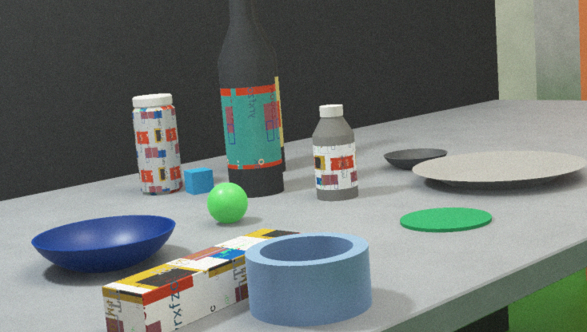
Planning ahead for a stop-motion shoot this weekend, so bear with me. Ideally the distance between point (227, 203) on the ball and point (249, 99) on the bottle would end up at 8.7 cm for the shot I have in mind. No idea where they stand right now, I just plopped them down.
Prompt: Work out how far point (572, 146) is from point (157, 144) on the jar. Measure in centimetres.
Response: 65.3 cm.

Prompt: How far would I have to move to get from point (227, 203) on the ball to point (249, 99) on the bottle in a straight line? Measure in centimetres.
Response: 19.7 cm.

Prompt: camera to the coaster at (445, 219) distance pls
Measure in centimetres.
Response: 92.4 cm.

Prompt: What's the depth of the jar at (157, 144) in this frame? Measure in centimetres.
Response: 121.1 cm.

